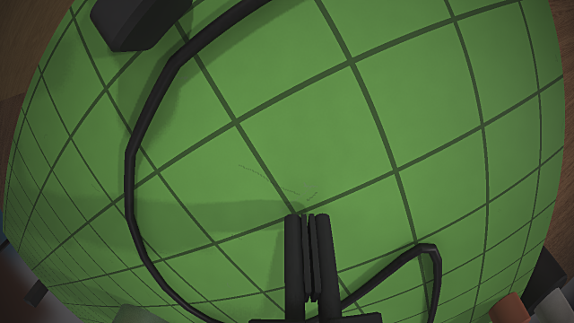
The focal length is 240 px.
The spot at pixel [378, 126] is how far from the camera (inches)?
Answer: 3.4 in
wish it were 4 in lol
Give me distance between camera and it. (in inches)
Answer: 3.4 in
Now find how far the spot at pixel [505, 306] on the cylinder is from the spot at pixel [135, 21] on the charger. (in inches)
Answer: 13.9 in
